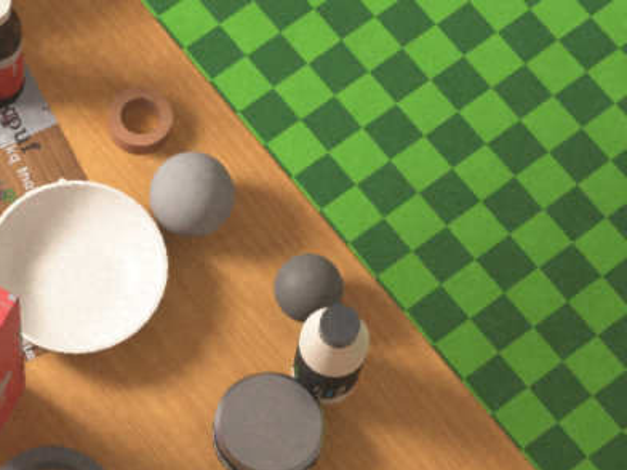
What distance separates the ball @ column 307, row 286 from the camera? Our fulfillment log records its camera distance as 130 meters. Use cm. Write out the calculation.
130 meters can't be right, so I'll go by the picture.
Actual span ≈ 5.3 cm
Edge pixels: (276, 301), (337, 268)
Apparent span = √((337 − 276)² + (301 − 268)²) = 69 px
Focal length ≈ 2330 px
Depth = focal length × actual span ÷ apparent span = 2330 × 5.3 ÷ 69 = 179.0 cm
